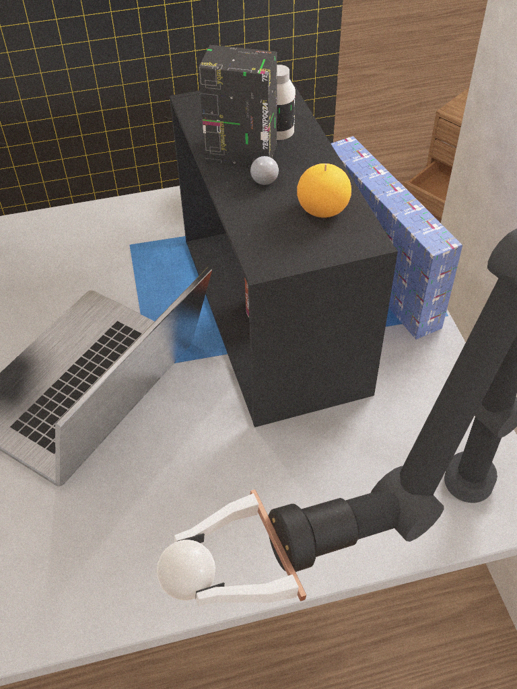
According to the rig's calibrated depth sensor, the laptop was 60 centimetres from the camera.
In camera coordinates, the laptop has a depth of 60 centimetres.
